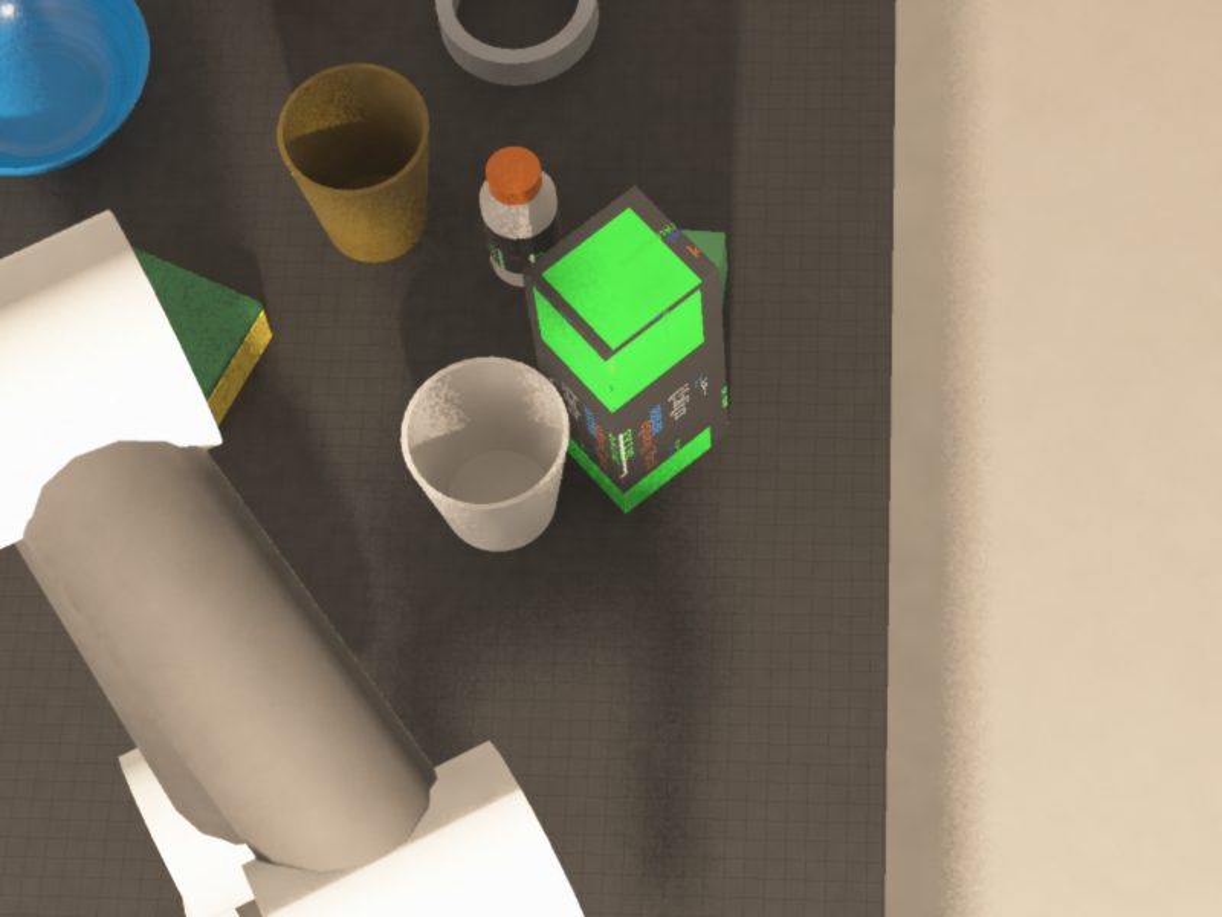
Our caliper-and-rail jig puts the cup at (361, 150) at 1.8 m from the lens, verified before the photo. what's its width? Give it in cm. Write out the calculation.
Distance from the camera: about 180.0 cm (as stated)
Endpoints: (286, 162), (426, 162)
Apparent size = 426 - 286 = 140 px
Focal length: about 3060 px
True size = distance from the camera * apparent size / focal length = 180.0 * 140 / 3060 = 8.2 cm
